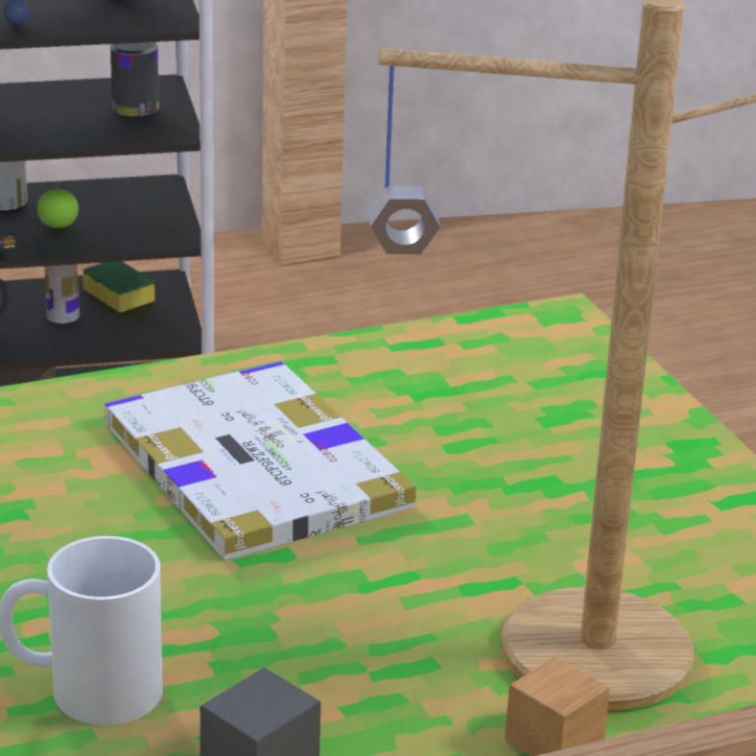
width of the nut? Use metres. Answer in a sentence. For the nut, the width is 0.04 m.
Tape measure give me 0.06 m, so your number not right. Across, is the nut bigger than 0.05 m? yes
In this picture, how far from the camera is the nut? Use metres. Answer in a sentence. The nut has a depth from the camera of 1.88 m.
